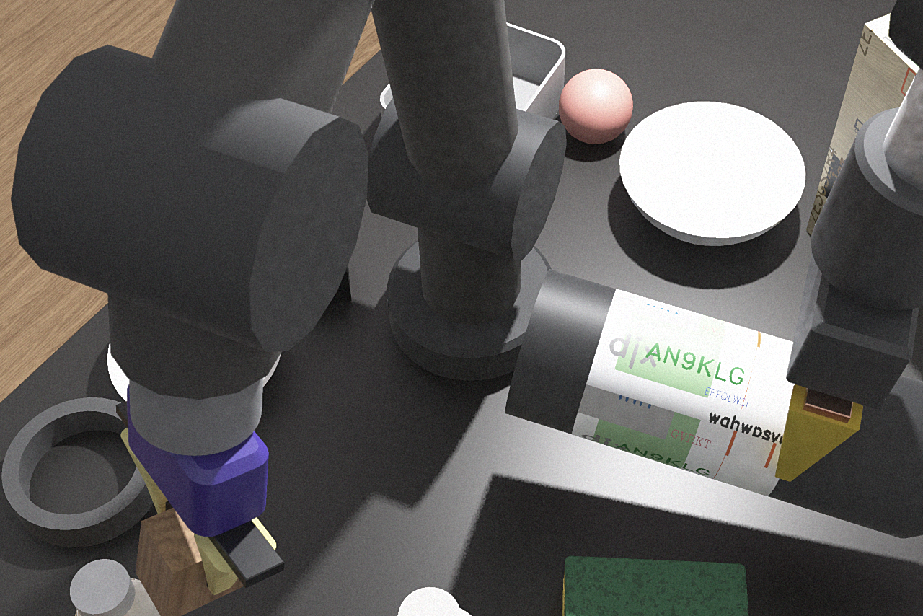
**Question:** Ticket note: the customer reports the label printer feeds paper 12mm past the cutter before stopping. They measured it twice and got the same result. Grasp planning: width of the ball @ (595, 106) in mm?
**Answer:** 55mm

